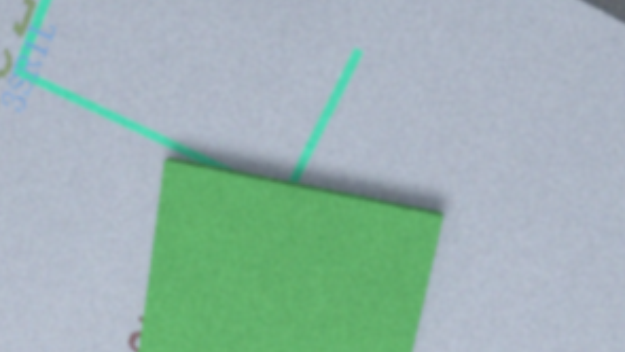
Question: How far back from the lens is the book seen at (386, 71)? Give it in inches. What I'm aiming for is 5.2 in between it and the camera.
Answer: 5.8 in

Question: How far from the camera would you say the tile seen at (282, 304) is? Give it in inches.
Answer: 6.5 in

